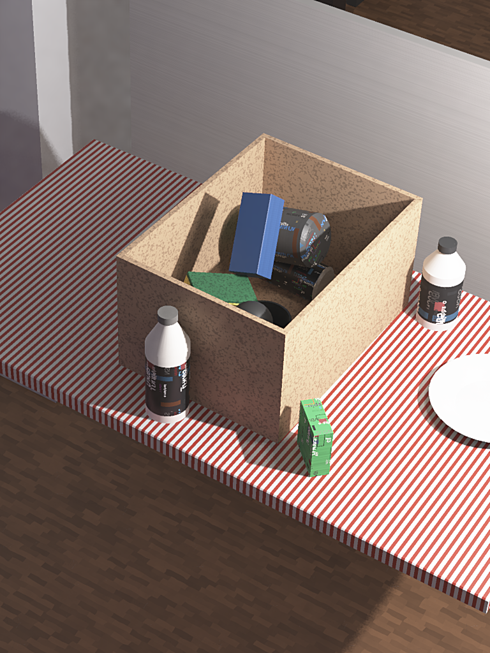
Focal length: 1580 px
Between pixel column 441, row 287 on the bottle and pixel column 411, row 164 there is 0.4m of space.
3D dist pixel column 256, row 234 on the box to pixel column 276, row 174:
0.3m
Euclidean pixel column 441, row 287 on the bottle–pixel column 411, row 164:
0.4m
